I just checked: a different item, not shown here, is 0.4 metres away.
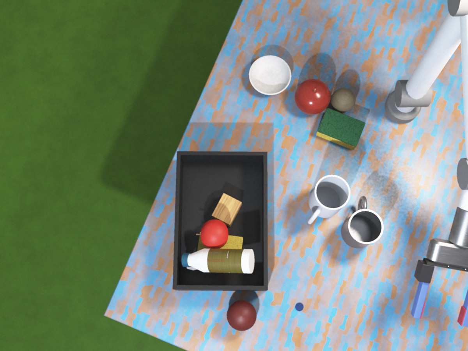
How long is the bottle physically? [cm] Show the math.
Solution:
Distance from the camera ≈ 124.3 cm
Endpoints: (181, 260), (254, 261)
Size in the image = √((254 - 181)² + (261 - 260)²) = 73 px
Focal length ≈ 590 px
Physical size = distance from the camera · size in the image / focal length = 124.3 · 73 / 590 = 15.4 cm
